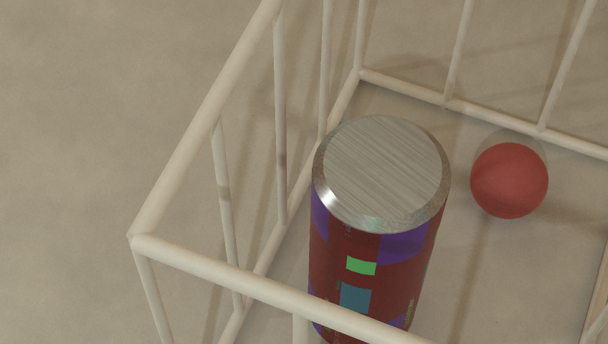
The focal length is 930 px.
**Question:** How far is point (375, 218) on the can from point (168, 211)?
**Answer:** 18.2 centimetres.

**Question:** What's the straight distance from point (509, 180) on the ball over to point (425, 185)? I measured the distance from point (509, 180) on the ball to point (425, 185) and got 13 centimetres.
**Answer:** 13 centimetres.

